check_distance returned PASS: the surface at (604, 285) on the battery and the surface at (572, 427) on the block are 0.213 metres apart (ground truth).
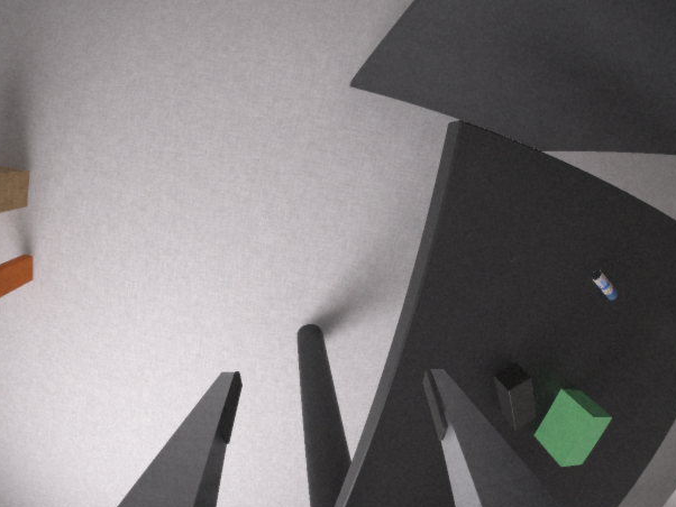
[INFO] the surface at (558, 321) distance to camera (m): 0.441
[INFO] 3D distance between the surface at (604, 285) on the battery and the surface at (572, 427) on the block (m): 0.213
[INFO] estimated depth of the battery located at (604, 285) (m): 0.421
